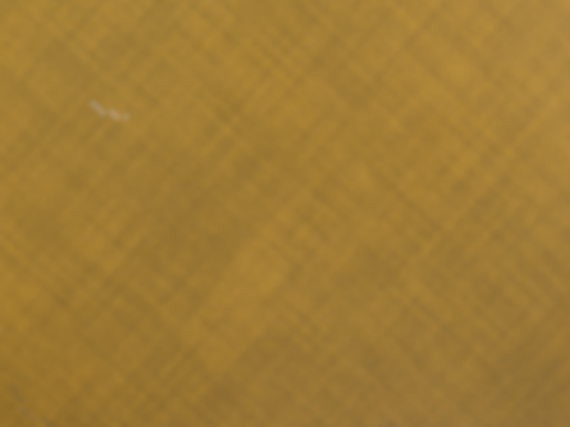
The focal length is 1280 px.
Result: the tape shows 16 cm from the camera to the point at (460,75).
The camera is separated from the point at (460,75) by 16 cm.
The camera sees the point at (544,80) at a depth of 15.9 cm.
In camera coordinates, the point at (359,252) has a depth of 16.4 cm.
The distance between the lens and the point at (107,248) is 16.6 cm.
